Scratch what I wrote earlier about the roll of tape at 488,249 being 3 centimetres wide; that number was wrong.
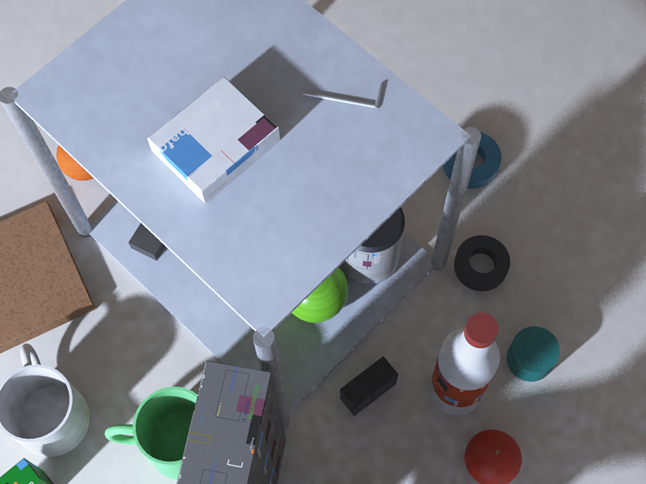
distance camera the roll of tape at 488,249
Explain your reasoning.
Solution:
Actual size ≈ 6.2 cm
Edges: (456, 253), (506, 273)
Size in pixels = √((506 − 456)² + (273 − 253)²) = 54 px
Focal length ≈ 1040 px
Depth = focal length × actual size ÷ size in pixels = 1040 × 6.2 ÷ 54 = 119.4 cm
